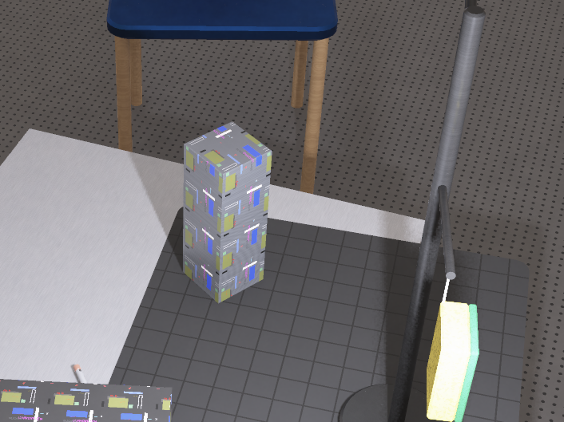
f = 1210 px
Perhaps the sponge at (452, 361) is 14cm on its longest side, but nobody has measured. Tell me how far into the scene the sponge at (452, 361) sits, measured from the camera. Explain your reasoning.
Physical span ≈ 9.8 cm
Edges: (440, 420), (464, 303)
Span in pixels = √((464 − 440)² + (420 − 303)²) = 119 px
Depth = focal length × physical span ÷ span in pixels = 1210 × 9.8 ÷ 119 = 99.6 cm
